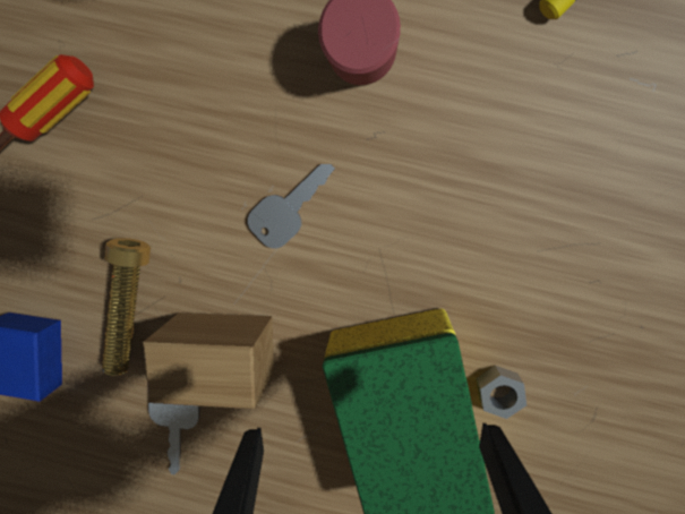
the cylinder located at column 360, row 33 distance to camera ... 15.4 cm
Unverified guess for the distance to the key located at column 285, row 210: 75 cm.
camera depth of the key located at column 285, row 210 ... 20.1 cm
